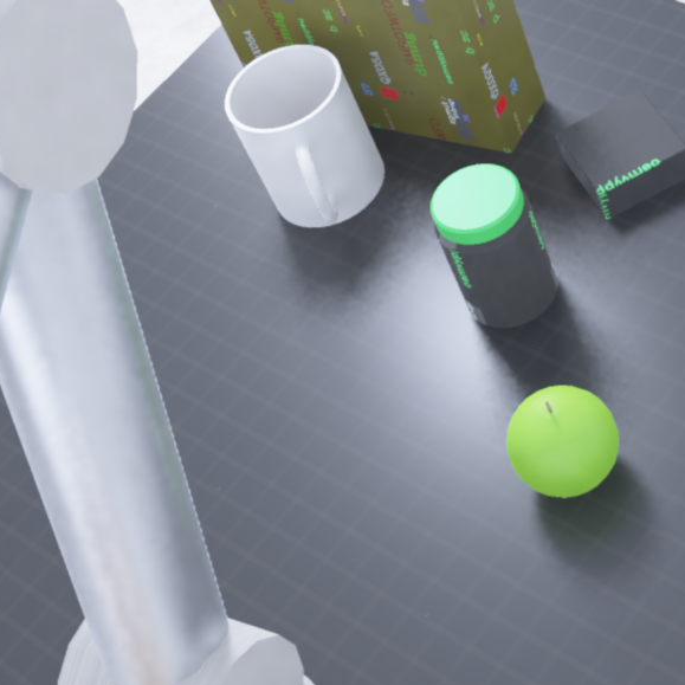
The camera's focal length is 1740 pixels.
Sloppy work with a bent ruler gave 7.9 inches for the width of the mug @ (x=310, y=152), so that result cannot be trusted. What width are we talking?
3.5 inches.
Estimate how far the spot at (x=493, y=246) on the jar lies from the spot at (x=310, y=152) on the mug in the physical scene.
7.8 inches.
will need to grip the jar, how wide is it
2.6 inches.
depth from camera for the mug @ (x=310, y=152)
50.5 inches.
